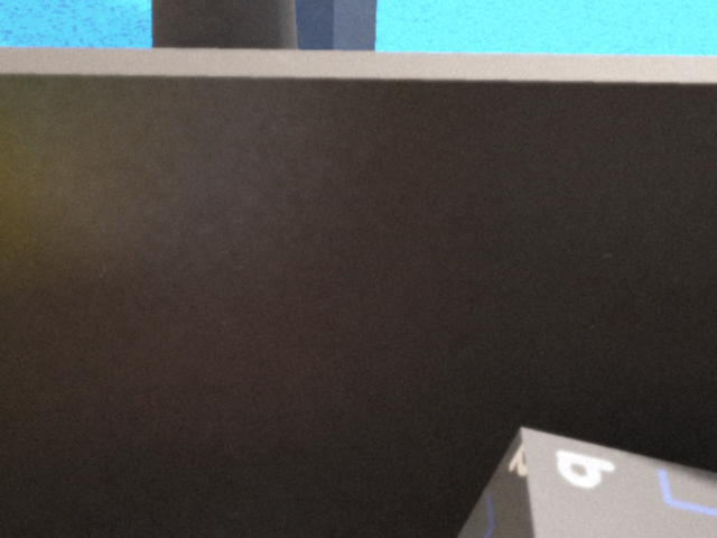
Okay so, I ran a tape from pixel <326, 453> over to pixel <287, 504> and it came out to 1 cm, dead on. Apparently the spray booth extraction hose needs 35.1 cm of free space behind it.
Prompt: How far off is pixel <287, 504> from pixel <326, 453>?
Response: 1 cm

